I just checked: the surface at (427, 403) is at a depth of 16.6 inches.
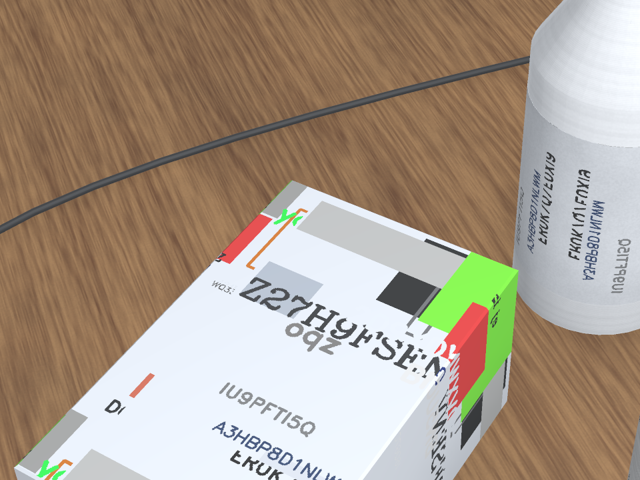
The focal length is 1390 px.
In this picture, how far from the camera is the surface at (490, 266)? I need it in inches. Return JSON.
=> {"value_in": 17.9}
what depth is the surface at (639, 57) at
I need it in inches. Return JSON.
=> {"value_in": 17.5}
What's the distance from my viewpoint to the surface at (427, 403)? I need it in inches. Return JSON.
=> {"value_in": 16.6}
